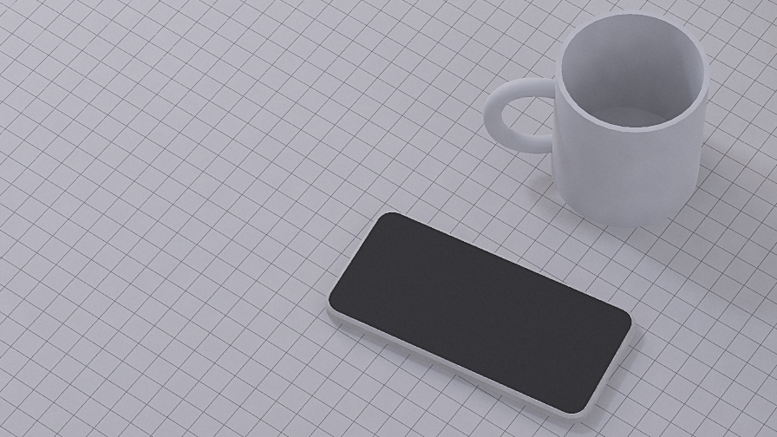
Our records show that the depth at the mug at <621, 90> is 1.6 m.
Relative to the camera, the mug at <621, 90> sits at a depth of 1.6 m.
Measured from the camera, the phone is 1.5 m away.
